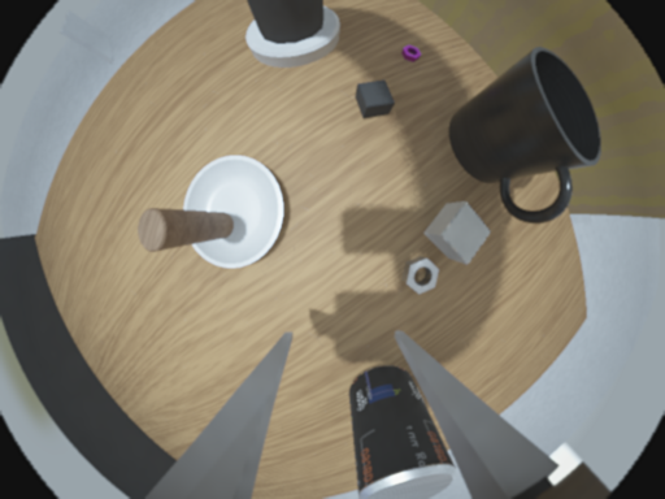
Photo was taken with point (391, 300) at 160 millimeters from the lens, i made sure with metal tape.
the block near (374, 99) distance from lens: 124 millimeters
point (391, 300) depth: 160 millimeters
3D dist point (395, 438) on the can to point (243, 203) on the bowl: 173 millimeters
